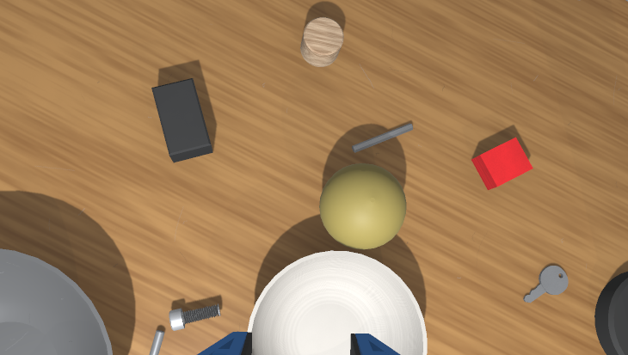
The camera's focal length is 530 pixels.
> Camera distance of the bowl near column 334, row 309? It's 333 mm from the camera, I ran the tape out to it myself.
333 mm
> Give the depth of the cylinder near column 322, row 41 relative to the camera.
~346 mm
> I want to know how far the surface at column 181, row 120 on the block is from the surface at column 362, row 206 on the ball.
~122 mm
